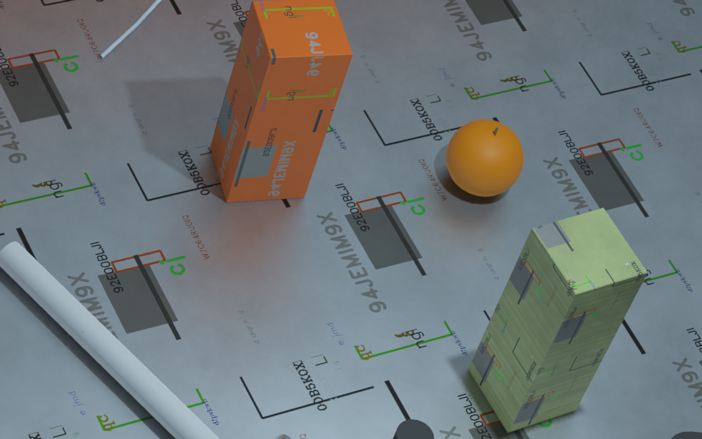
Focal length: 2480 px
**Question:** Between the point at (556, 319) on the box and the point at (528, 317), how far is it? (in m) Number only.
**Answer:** 0.04

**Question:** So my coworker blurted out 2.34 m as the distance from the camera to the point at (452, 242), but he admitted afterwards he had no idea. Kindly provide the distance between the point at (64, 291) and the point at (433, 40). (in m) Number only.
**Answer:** 0.51

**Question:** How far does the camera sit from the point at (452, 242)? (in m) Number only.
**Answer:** 2.25

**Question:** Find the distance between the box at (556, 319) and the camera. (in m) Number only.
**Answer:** 2.02

